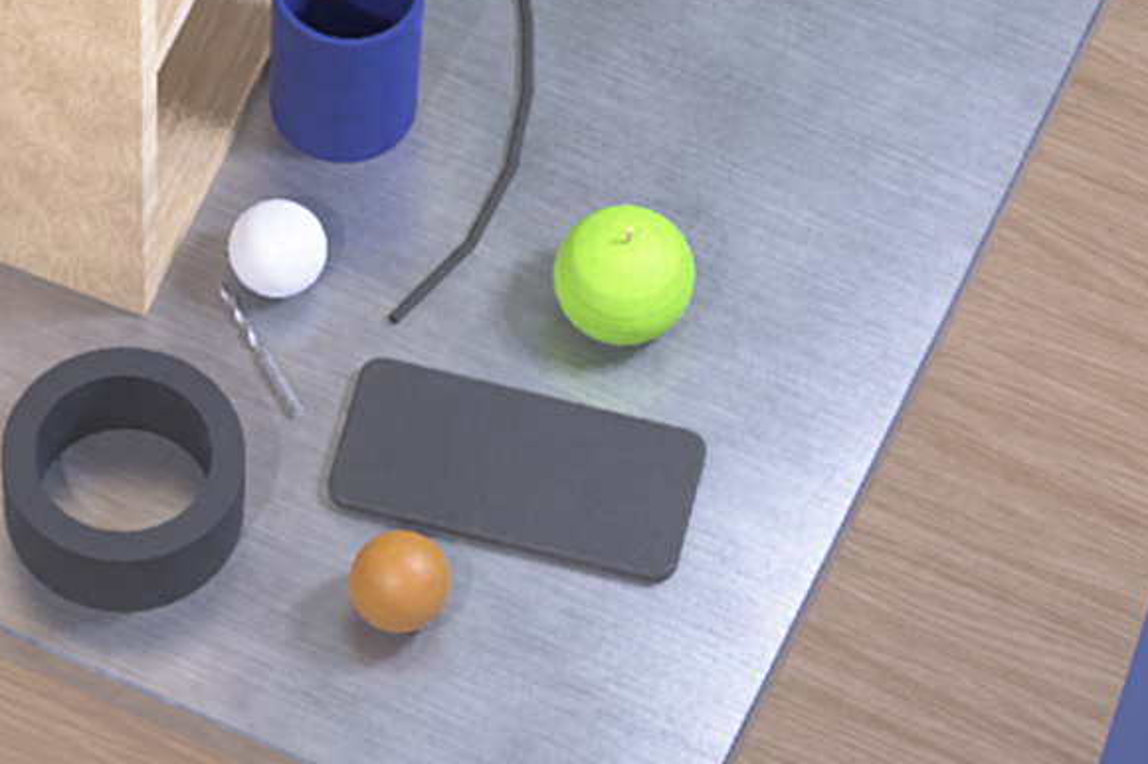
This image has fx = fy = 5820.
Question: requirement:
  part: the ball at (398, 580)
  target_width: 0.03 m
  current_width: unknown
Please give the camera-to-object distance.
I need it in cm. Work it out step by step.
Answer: Physical span ≈ 4.2 cm
Edge pixels: (364, 546), (434, 616)
Span in pixels = √((434 - 364)² + (616 - 546)²) = 99 px
Depth = focal length · physical span / span in pixels = 5820 · 4.2 / 99 = 246.9 cm
